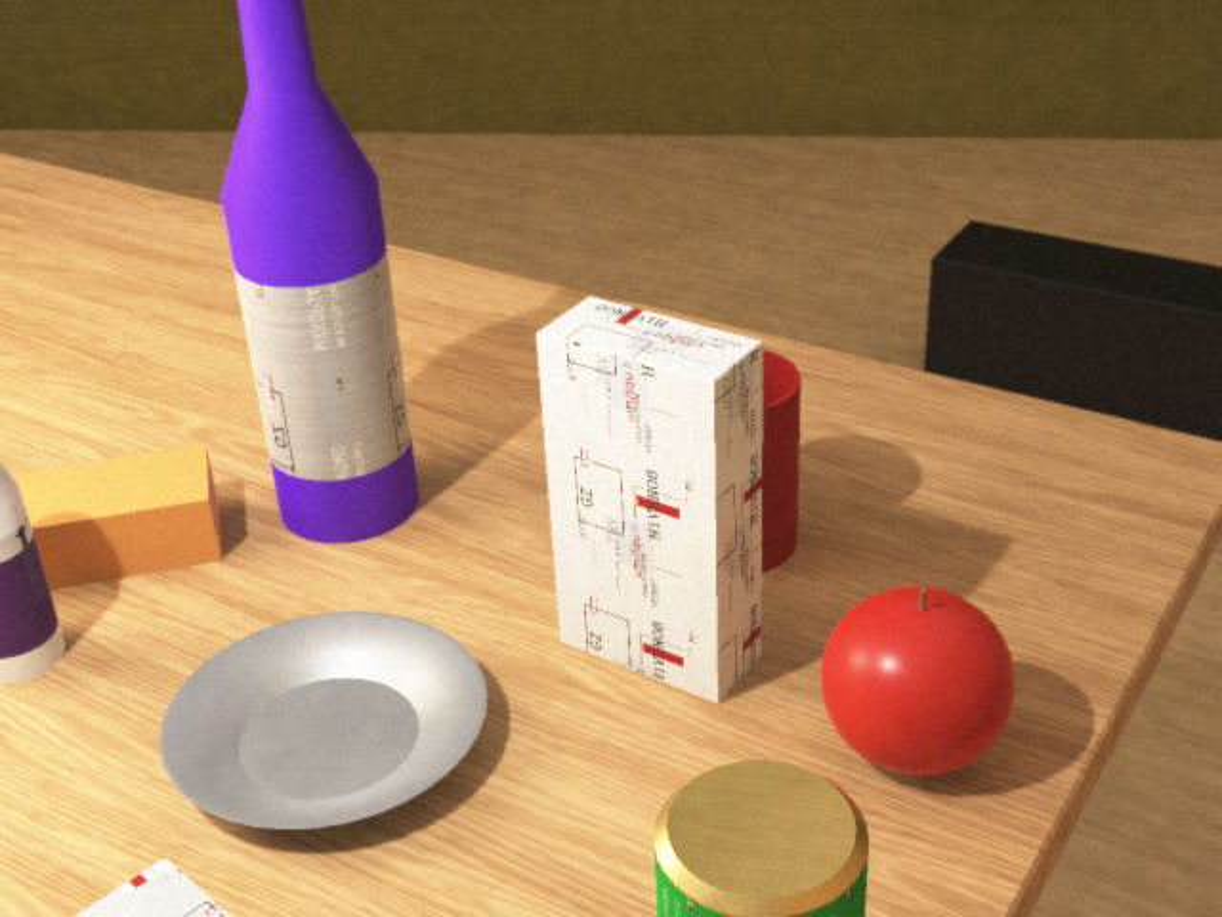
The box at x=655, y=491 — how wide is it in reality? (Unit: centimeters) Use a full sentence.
The box at x=655, y=491 measures 9.5 centimetres across.

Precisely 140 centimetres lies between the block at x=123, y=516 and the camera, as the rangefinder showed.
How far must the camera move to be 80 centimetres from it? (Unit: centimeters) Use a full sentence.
Going by the figure you gave, it's 60 centimetres.

